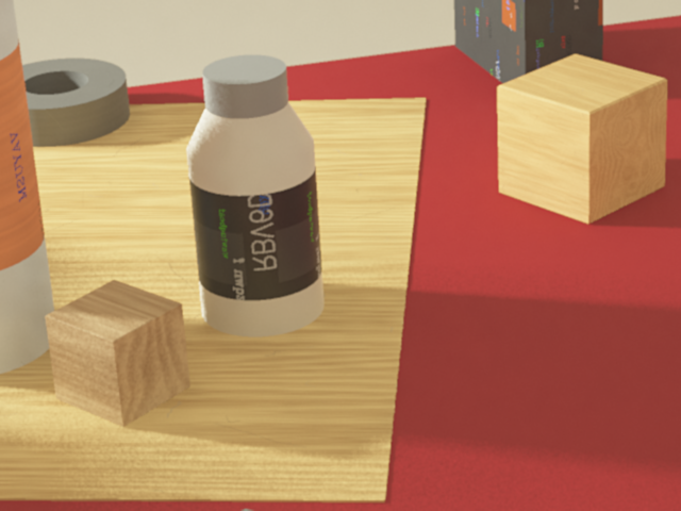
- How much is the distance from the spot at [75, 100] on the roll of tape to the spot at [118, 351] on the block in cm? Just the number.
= 26.8
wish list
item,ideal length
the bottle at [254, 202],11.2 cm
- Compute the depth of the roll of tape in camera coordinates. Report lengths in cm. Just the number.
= 87.2
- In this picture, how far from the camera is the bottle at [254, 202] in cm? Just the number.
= 66.8
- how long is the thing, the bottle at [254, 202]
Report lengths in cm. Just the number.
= 10.2
